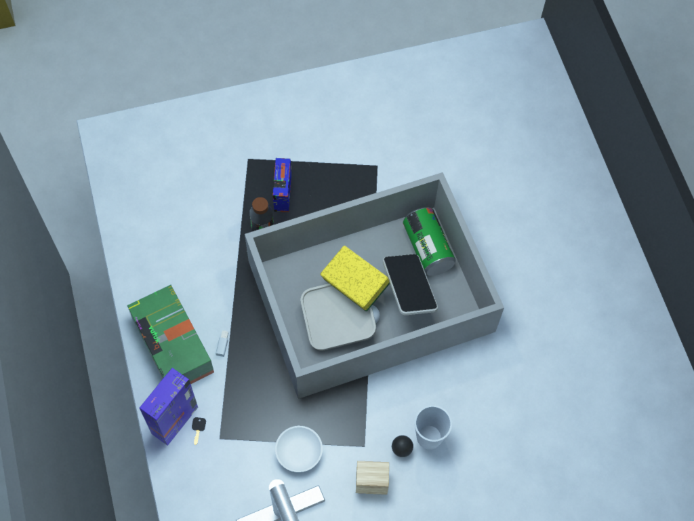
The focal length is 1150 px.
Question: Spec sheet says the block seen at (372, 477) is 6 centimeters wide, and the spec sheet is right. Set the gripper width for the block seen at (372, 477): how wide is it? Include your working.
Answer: Physical size = 6.0 cm (from the question)
No estimate is needed, so the answer is 6.0 cm.
